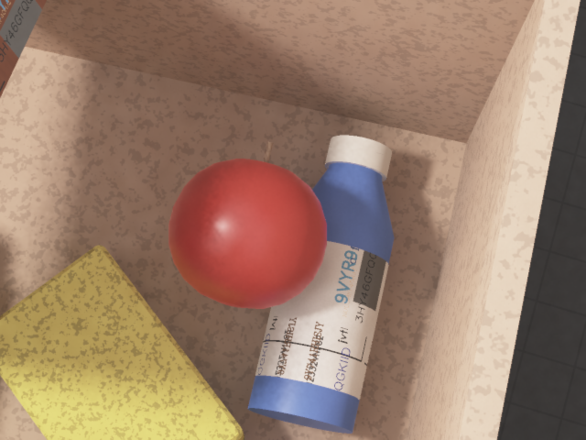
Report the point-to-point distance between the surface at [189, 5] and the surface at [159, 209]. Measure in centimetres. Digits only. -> 12.5
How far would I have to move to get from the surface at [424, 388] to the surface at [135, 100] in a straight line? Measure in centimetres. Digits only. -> 20.7
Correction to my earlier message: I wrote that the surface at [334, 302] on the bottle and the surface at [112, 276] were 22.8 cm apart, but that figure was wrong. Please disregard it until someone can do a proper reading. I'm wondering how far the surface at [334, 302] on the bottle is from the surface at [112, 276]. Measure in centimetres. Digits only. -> 10.2
